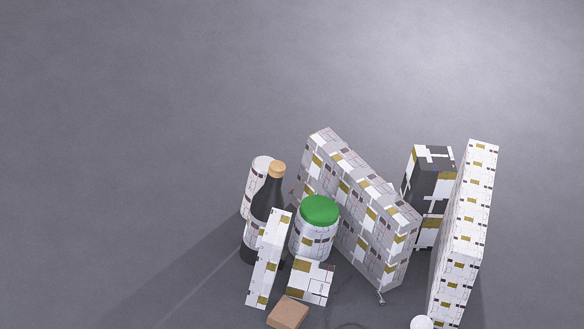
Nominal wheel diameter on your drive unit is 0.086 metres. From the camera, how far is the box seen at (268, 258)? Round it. Approximately 3.9 metres.
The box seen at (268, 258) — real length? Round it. Estimated 0.2 metres.
